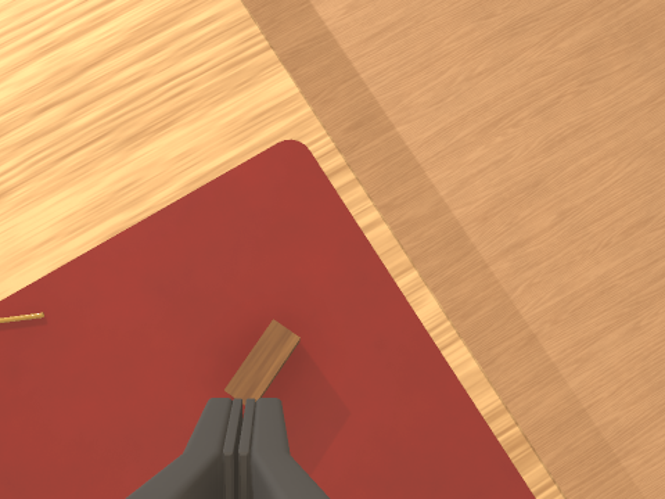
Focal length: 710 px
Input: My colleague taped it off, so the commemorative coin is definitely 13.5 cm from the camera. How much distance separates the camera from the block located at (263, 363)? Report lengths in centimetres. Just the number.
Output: 42.7
